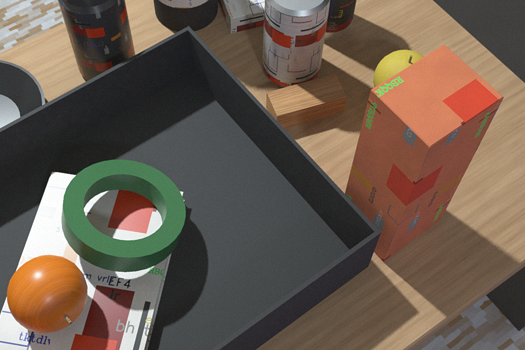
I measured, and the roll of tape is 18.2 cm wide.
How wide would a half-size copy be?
9.1 cm.

